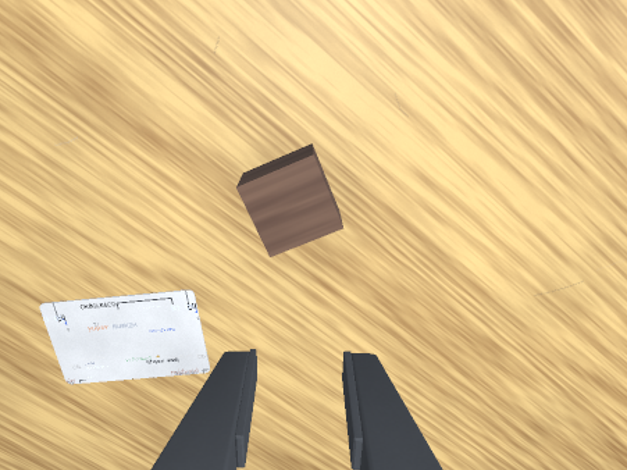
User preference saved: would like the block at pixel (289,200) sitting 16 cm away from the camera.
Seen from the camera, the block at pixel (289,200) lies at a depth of 21.6 cm.
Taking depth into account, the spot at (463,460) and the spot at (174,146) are 25.7 cm apart.
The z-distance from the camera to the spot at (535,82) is 22.9 cm.
